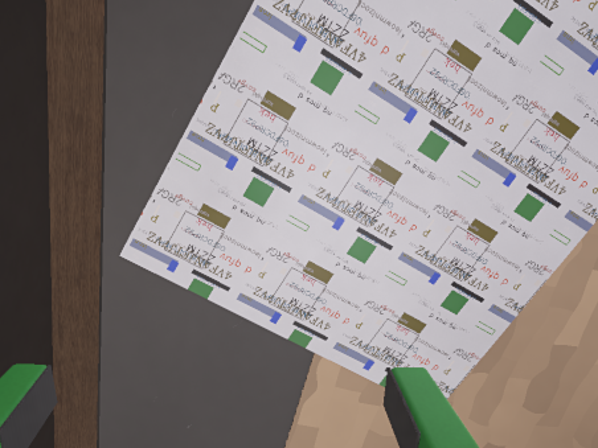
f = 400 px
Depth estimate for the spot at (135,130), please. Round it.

The spot at (135,130) sits about 18 cm away.

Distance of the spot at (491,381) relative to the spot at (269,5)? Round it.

About 24 cm apart.

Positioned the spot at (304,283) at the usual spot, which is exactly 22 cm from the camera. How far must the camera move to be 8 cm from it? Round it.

That comes to 14 cm.

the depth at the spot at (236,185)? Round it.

It's 20 cm away.

